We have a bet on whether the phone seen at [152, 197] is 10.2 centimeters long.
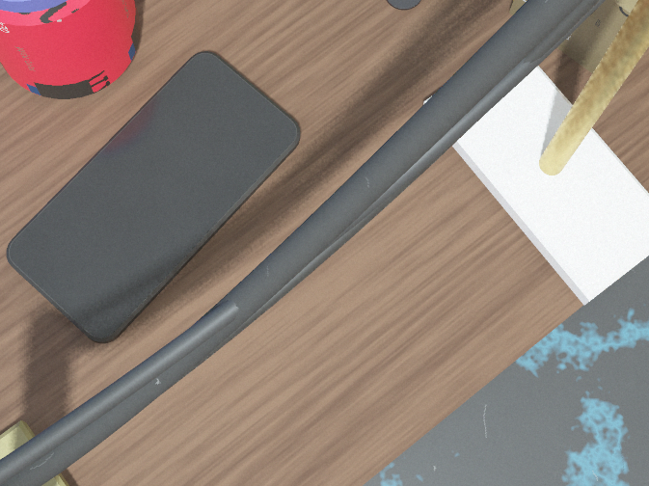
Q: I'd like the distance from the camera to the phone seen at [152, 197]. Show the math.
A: Real size ≈ 14.5 cm
Edges: (51, 302), (254, 87)
Size in the image = √((254 − 51)² + (302 − 87)²) = 296 px
Focal length ≈ 1220 px
Distance = focal length × real size ÷ size in the image = 1220 × 14.5 ÷ 296 = 59.8 cm
